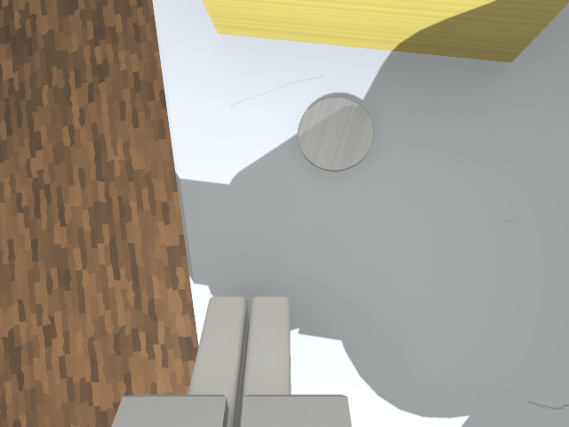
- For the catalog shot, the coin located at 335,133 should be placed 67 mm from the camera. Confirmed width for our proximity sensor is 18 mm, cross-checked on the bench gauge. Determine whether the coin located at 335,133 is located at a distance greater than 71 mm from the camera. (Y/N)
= Y
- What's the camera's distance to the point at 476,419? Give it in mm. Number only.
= 100
